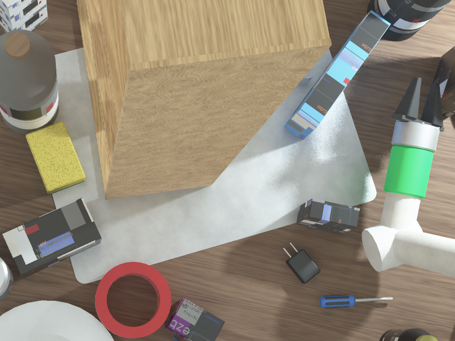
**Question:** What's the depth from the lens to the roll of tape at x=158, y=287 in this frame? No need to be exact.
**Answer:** 1.4 m

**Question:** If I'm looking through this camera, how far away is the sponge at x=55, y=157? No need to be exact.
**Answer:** 1.4 m

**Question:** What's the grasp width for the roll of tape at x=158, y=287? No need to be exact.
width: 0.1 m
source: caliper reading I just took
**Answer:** 0.1 m

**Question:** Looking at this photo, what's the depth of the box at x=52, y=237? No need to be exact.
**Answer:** 1.3 m

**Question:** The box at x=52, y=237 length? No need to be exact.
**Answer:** 0.1 m

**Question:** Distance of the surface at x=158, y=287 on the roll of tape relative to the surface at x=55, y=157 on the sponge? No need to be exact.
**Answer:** 0.2 m

